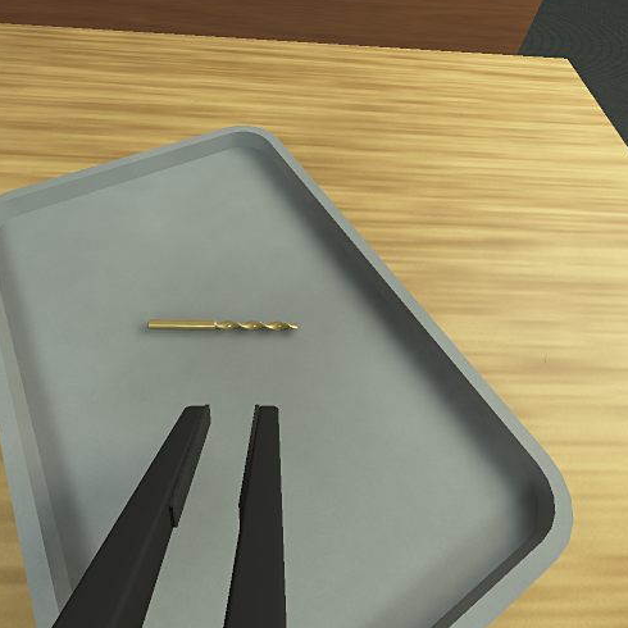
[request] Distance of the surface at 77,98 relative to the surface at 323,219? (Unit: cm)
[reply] 18.1 centimetres
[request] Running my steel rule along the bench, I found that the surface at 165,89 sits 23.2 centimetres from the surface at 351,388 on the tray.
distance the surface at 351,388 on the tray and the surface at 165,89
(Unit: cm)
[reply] 23.2 centimetres
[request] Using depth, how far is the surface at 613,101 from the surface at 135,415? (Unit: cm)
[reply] 274.4 centimetres
